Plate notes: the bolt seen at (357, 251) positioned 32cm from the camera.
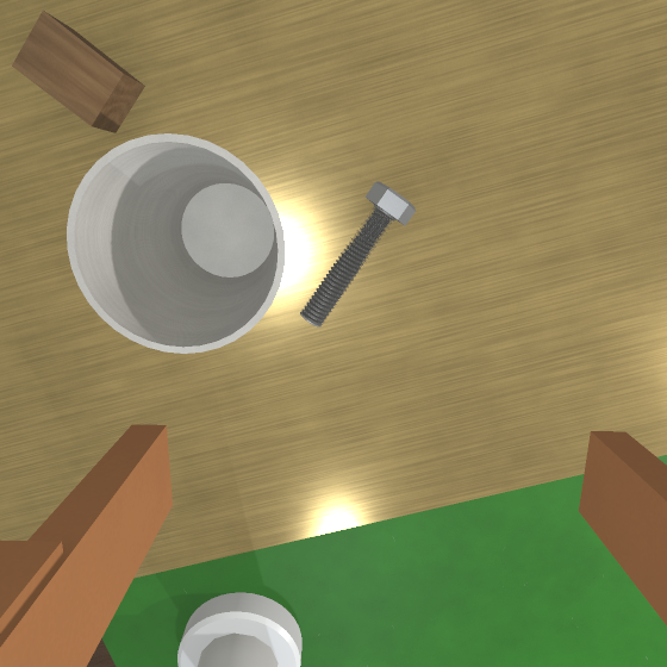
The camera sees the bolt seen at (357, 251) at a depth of 32cm.
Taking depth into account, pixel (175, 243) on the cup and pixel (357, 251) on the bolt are 11.4cm apart.
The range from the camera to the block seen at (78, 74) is 28.3cm.
